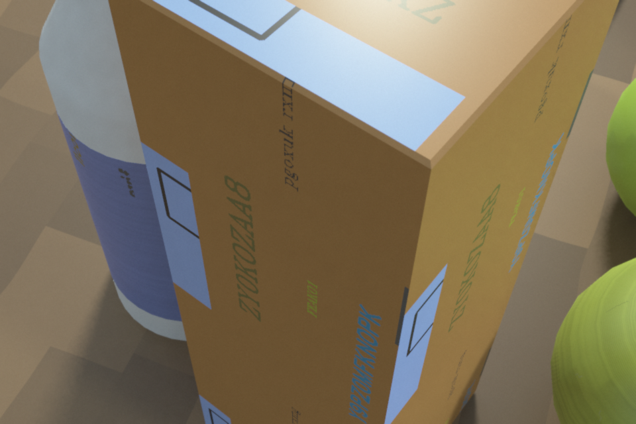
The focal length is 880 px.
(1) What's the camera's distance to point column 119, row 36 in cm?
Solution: 16.2 cm
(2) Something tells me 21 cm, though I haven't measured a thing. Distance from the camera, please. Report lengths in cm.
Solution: 16.2 cm
